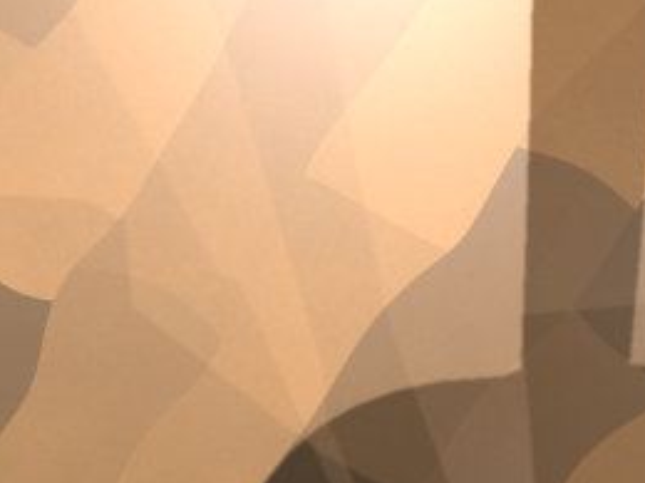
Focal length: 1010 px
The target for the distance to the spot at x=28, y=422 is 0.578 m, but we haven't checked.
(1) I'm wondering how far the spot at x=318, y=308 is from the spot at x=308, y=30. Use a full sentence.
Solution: The distance from the spot at x=308, y=30 to the spot at x=318, y=308 is 0.038 m.
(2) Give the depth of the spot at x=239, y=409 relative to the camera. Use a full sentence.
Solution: The range from the camera to the spot at x=239, y=409 is 0.149 m.
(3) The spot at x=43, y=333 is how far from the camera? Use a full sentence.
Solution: Measured from the camera, the spot at x=43, y=333 is 0.148 m away.
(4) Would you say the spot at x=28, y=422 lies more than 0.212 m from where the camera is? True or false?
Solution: false
